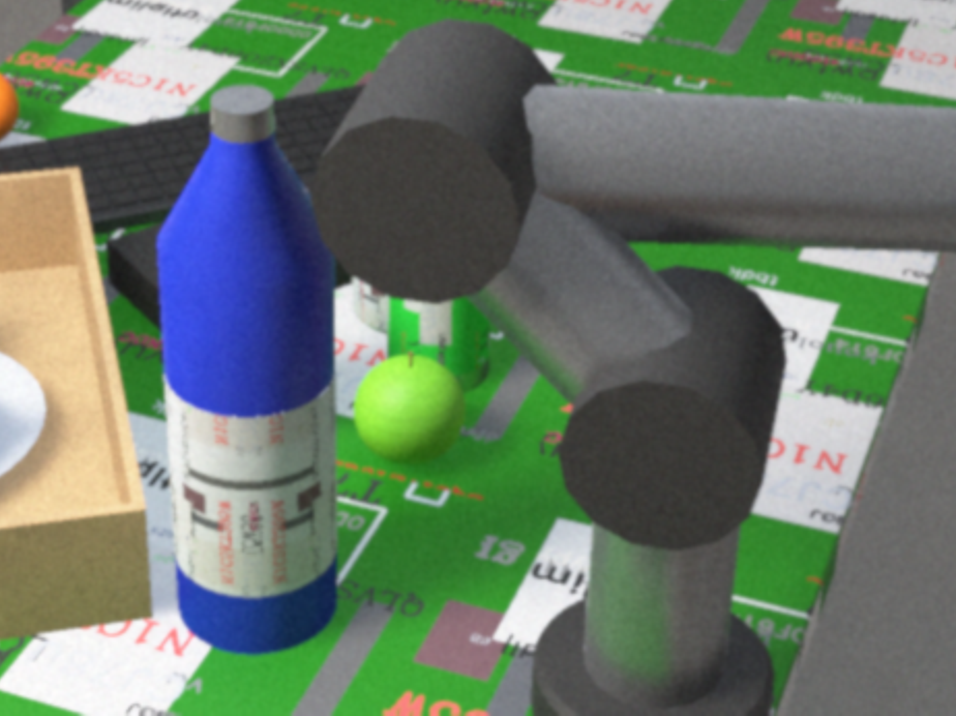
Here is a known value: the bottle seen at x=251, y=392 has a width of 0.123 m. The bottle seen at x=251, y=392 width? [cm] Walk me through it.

Physical span = 12.3 cm (as stated)
So the width is 12.3 cm.
